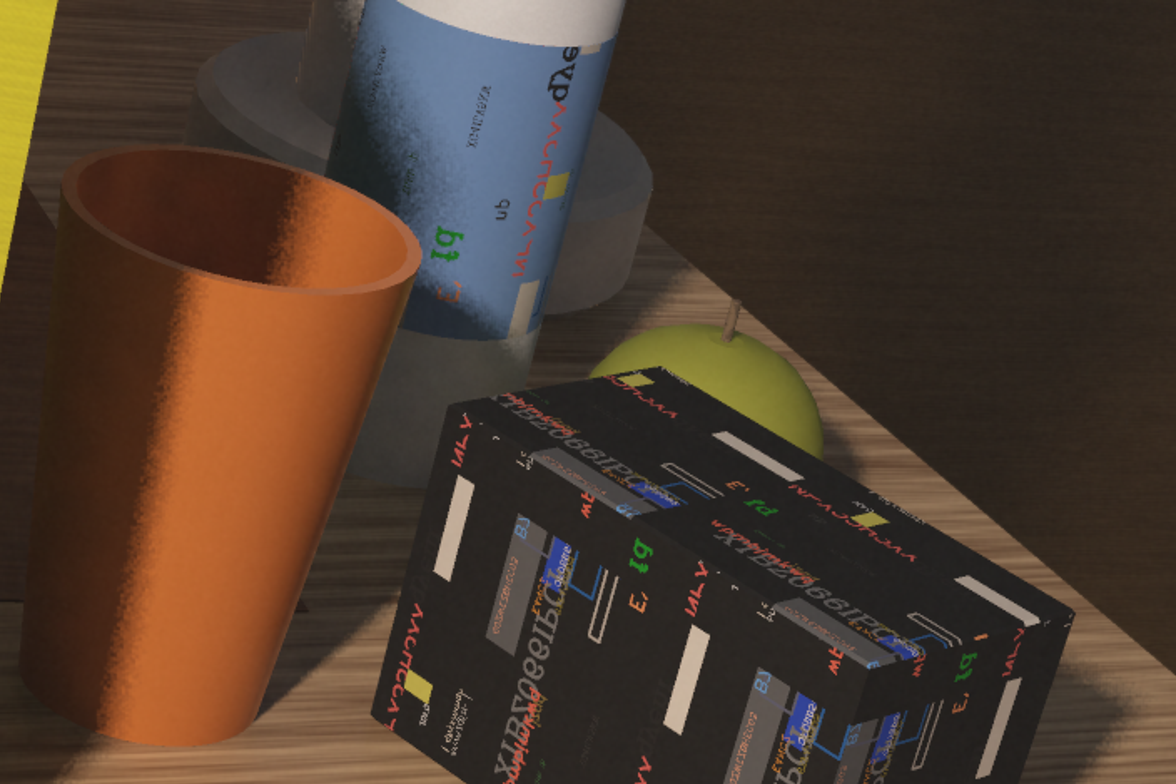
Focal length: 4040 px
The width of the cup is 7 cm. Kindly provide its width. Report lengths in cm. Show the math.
Real size = 7.0 cm (from the question)
There's nothing to calculate: the width is 7.0 cm.
